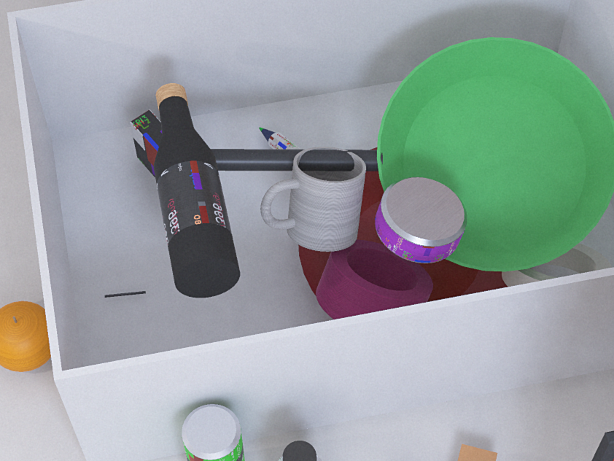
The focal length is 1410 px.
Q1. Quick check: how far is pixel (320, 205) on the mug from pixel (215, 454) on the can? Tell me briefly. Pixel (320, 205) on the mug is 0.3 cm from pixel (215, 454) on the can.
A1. About 0.3 m, going by the photo. Is 0.3 cm a typo?

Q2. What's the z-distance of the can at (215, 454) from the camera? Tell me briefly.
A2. 1.2 m, roughly.

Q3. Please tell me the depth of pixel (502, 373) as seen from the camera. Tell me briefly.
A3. It's 1.4 m away.

